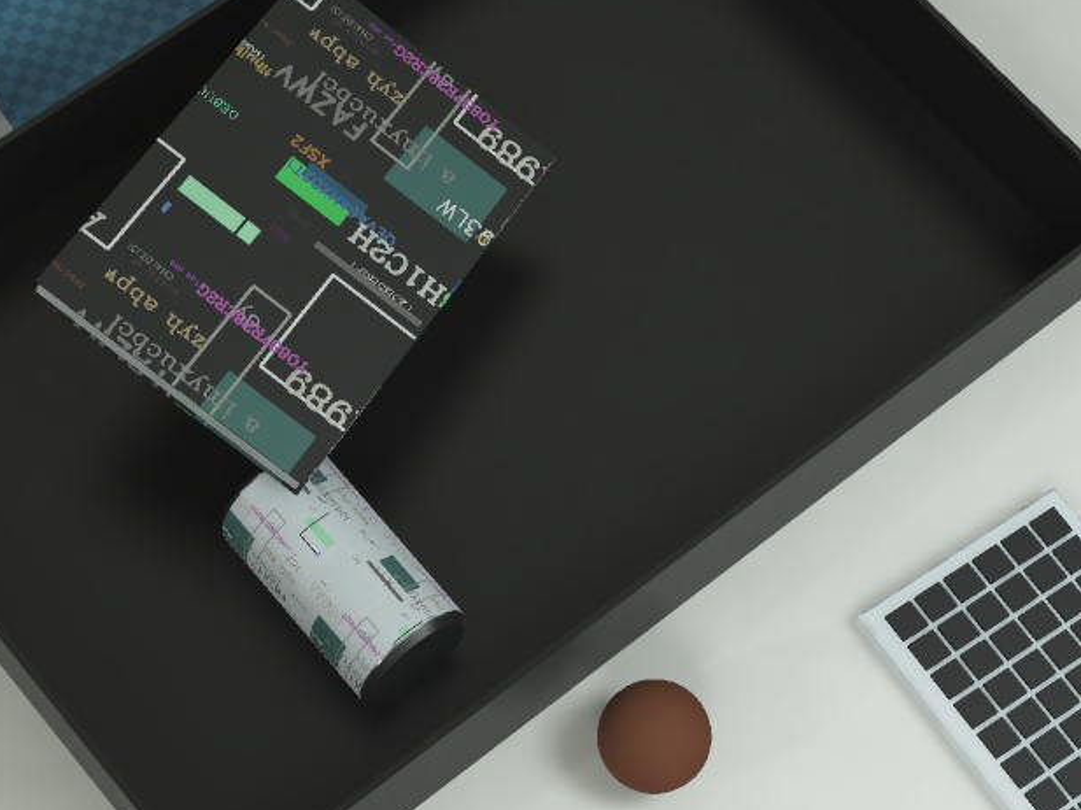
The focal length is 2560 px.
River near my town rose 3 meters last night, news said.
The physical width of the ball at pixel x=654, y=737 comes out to 0.05 meters.
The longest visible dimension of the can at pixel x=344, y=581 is 0.13 meters.
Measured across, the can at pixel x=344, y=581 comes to 0.06 meters.
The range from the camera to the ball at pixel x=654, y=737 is 1.24 meters.
